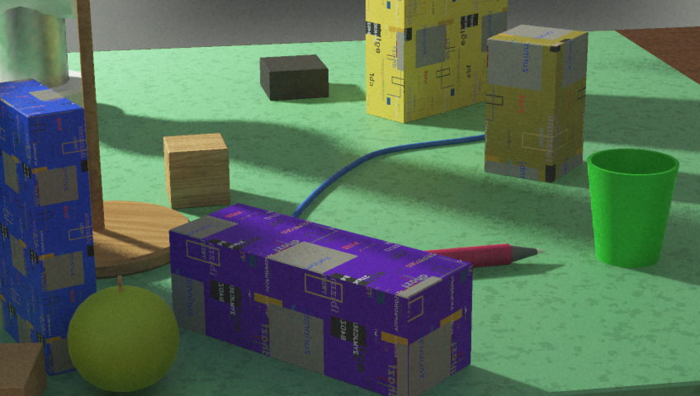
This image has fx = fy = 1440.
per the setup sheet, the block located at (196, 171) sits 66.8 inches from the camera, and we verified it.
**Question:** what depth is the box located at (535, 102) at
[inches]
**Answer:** 69.6

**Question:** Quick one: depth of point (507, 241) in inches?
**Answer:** 62.8

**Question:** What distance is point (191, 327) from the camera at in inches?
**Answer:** 53.9

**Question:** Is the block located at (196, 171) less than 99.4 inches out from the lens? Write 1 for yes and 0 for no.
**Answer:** 1

